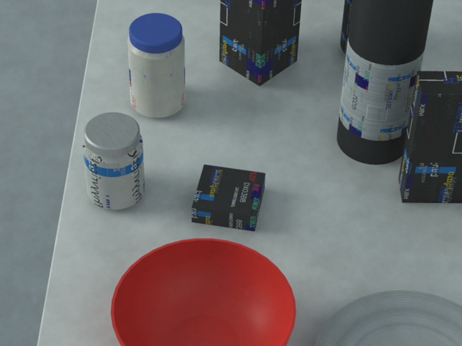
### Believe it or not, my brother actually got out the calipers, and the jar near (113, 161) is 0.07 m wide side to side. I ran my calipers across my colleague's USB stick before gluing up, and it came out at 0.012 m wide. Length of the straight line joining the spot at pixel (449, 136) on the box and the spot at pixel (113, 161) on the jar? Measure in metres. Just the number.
0.4

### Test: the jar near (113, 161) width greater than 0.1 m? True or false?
false

